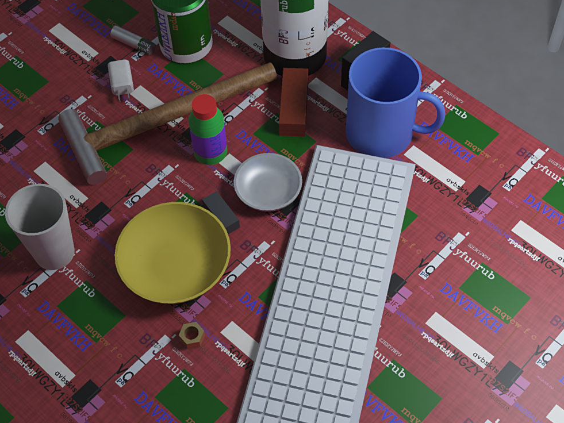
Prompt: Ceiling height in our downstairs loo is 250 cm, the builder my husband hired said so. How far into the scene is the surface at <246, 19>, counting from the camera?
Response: 141.6 cm

